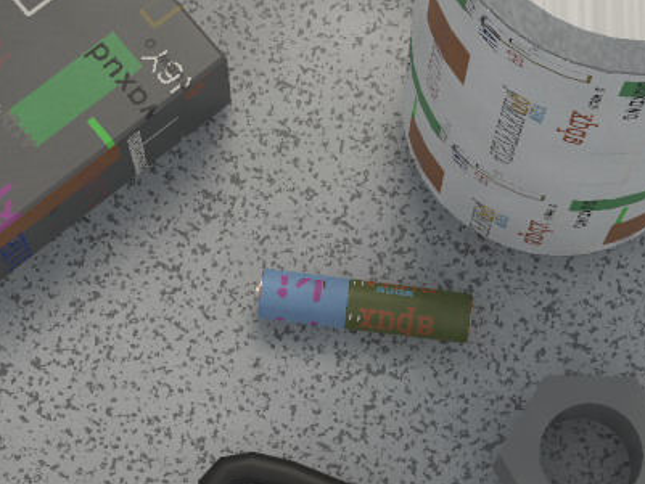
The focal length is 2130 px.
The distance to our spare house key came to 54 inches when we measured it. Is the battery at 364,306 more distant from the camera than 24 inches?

No

